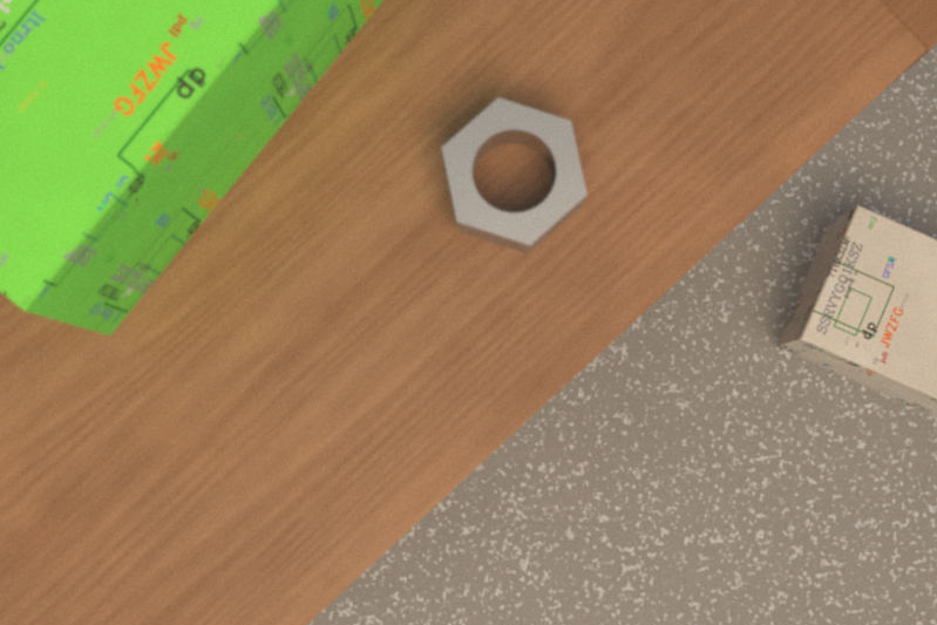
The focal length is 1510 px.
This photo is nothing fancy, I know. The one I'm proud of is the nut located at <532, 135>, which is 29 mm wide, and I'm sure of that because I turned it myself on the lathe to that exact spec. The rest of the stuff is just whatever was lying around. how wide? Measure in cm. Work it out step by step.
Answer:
Actual size ≈ 2.9 cm (from the question)
No estimate is needed, so the answer is 2.9 cm.
